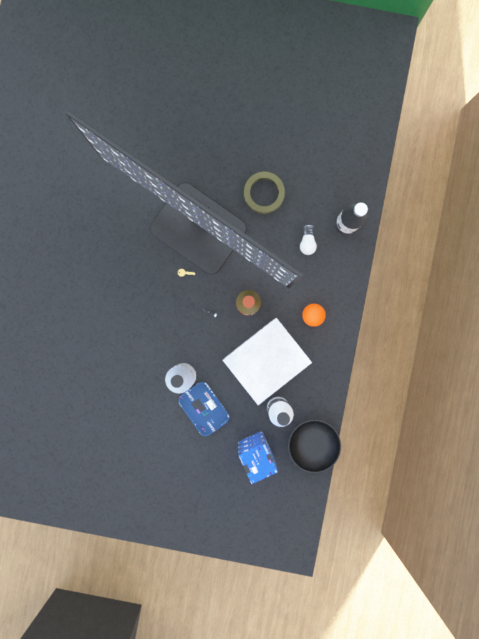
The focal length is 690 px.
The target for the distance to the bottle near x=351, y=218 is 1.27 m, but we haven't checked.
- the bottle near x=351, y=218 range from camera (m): 1.68
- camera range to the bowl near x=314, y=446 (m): 1.84
